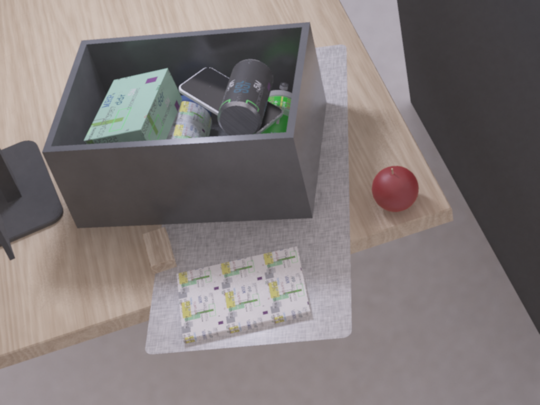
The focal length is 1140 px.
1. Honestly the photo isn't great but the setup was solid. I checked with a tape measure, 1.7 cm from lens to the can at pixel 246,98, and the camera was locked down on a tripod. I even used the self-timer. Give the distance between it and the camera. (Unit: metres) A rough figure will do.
It looks closer to 1.7 m, so I'd double-check that 1.7 cm.
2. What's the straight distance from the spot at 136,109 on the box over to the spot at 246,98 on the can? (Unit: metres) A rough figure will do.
Around 0.2 m
